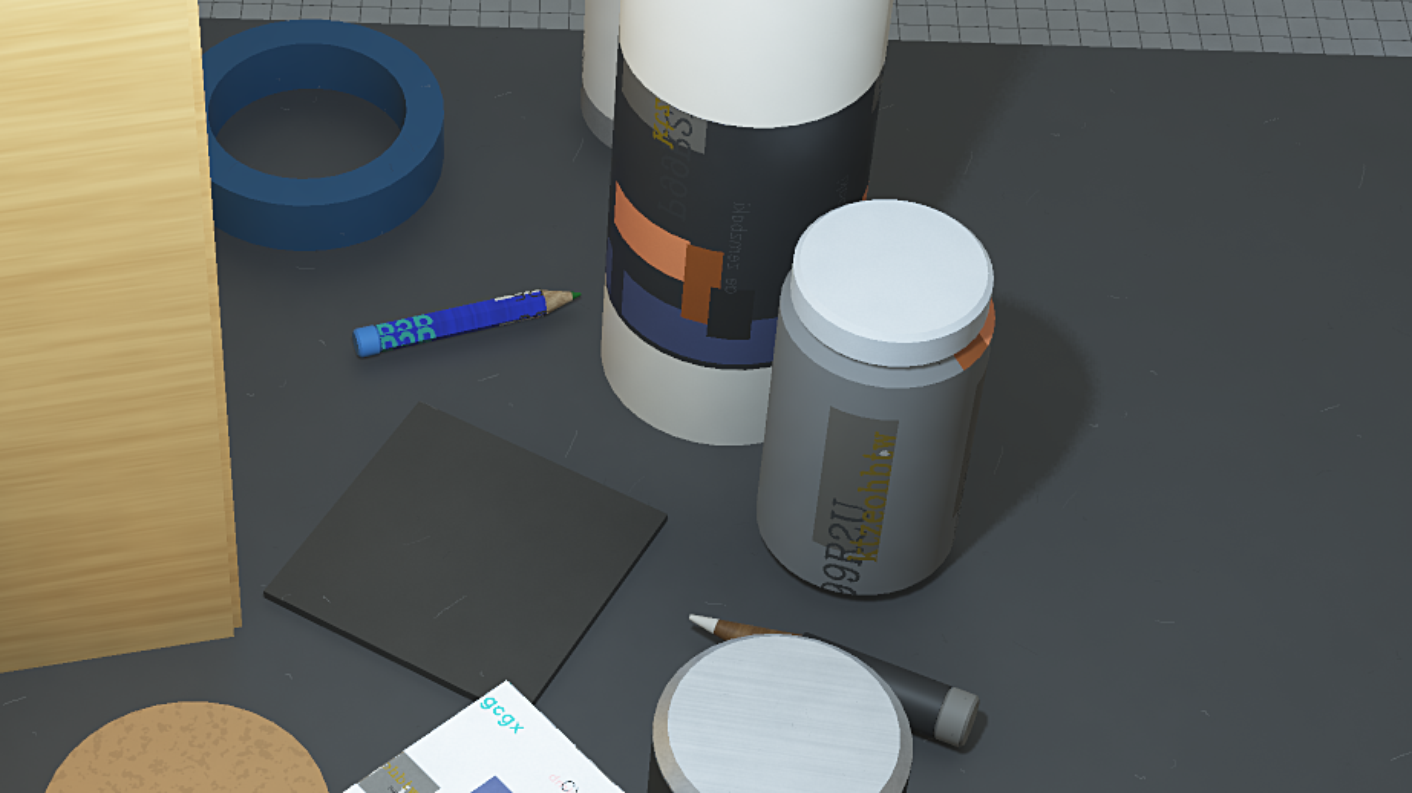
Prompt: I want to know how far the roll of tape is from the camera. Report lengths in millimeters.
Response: Roughly 1163 mm.

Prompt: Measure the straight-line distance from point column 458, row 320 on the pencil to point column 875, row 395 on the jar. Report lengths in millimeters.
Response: Roughly 203 mm.

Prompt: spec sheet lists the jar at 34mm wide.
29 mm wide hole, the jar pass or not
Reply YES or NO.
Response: NO.

